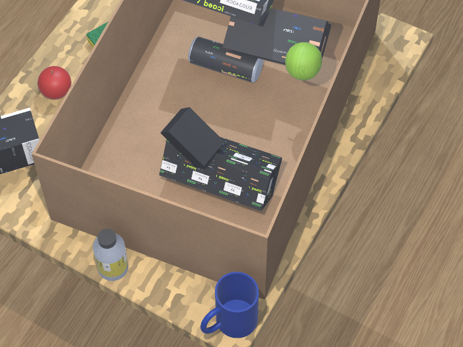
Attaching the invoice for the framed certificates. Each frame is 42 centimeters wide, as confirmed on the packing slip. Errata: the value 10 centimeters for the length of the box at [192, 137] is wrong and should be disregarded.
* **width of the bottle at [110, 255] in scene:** 5 centimeters
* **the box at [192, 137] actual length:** 9 centimeters
